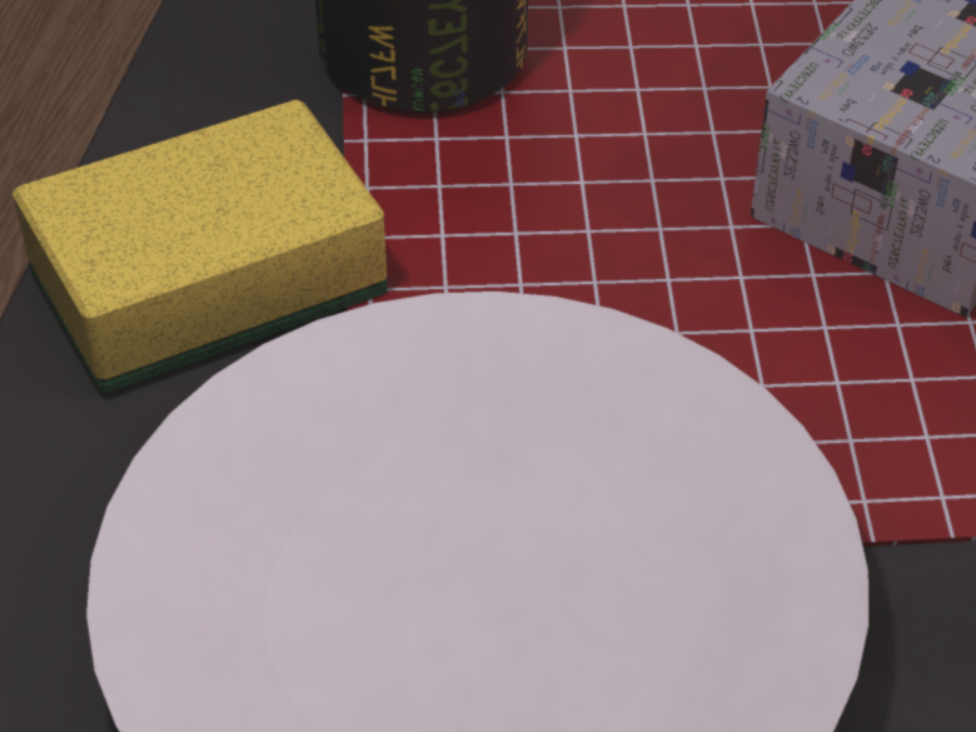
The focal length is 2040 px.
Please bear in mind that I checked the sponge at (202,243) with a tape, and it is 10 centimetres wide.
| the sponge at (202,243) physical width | 10 centimetres. |
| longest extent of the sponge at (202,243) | 15 centimetres. |
